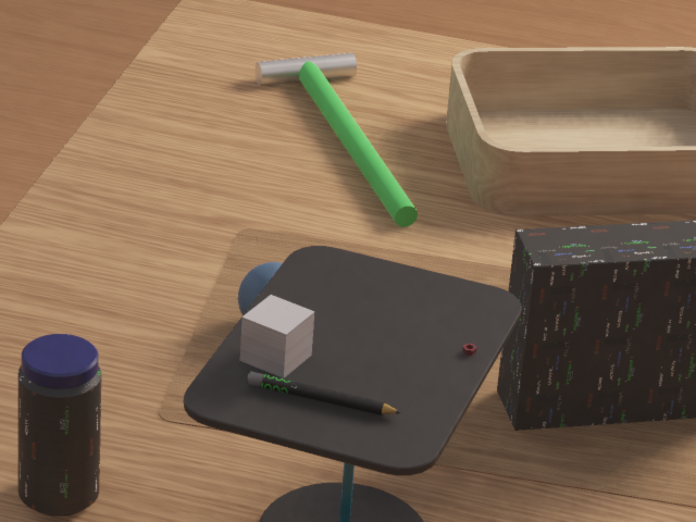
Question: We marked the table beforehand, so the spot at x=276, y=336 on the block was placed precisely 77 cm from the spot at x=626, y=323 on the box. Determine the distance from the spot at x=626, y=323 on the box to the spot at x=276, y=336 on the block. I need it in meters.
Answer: 0.77 metres

